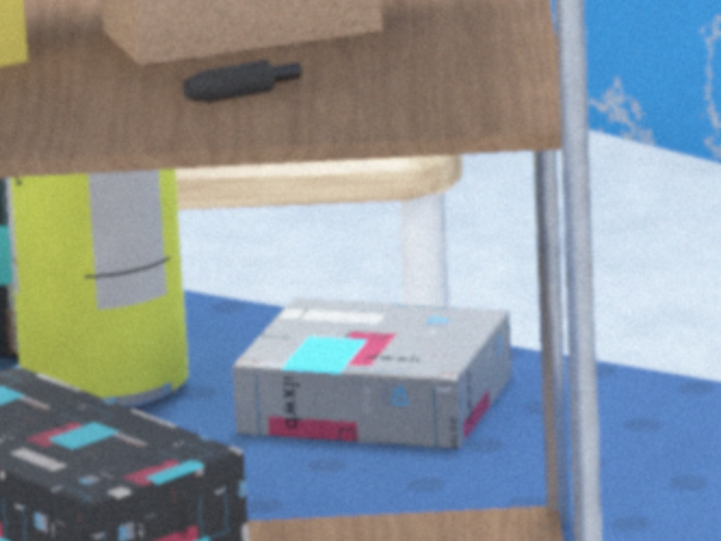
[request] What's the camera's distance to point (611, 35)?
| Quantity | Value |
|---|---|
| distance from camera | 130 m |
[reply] It looks closer to 4.71 m, so I'd double-check that 130 m.
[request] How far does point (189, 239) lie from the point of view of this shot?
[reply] about 4.51 m
